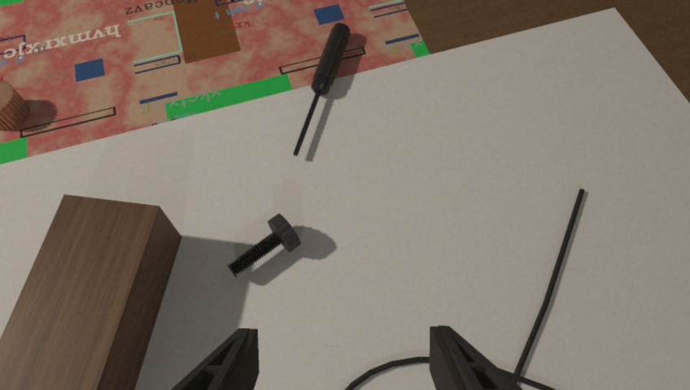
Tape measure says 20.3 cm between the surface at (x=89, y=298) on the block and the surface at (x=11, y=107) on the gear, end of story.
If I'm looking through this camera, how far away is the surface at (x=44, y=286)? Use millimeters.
313

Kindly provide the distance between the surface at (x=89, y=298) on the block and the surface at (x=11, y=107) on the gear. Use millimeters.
203

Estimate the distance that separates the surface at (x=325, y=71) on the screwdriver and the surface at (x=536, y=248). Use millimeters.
214

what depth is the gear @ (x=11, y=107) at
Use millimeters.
416

